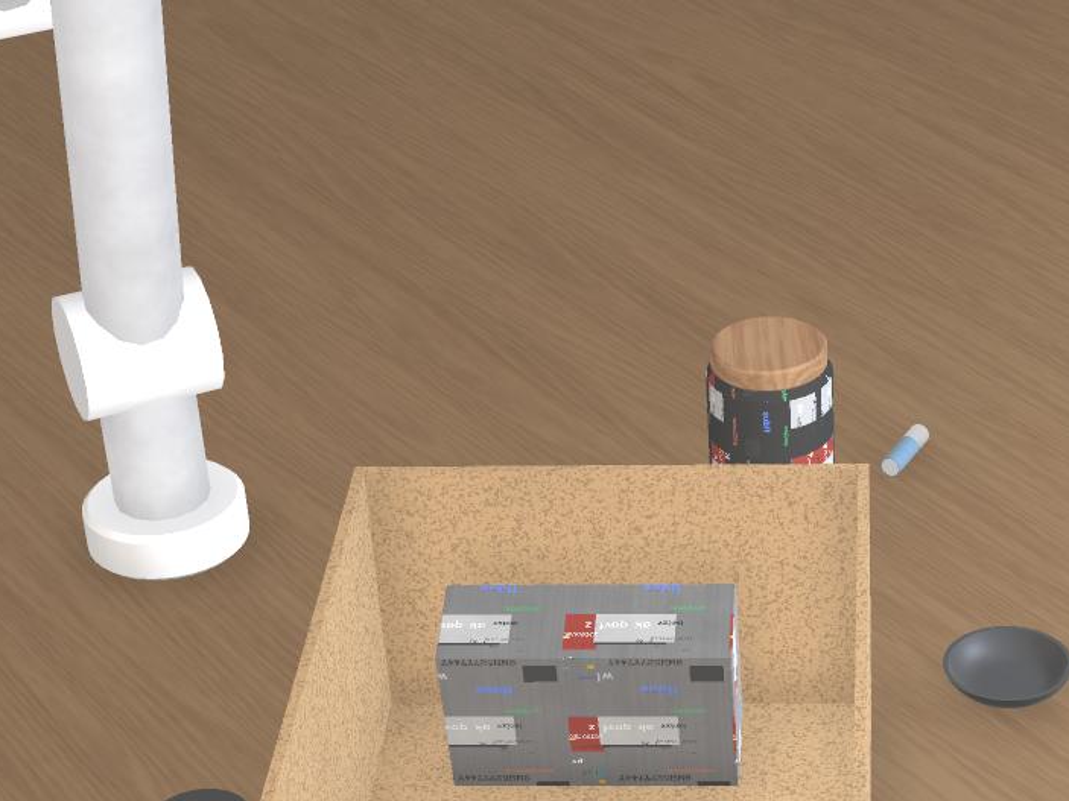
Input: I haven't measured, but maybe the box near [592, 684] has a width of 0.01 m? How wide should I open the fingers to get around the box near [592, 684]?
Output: 0.12 m
